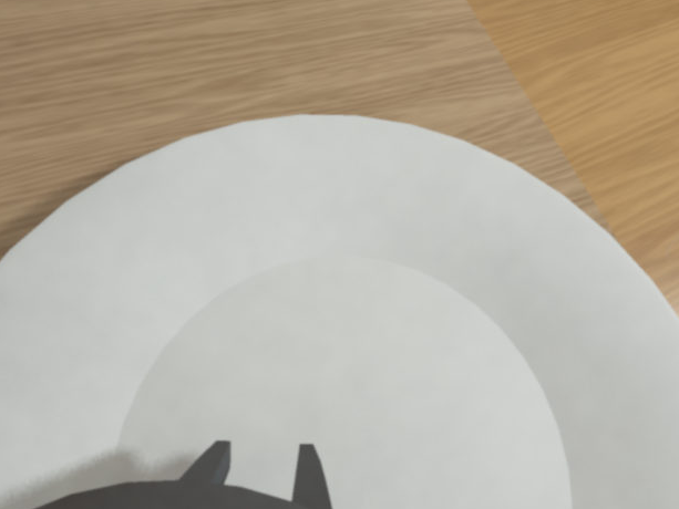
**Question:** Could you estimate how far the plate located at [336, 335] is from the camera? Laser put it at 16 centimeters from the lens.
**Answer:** 16 centimeters.

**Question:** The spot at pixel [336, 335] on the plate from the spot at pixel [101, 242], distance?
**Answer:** 8.8 centimeters.

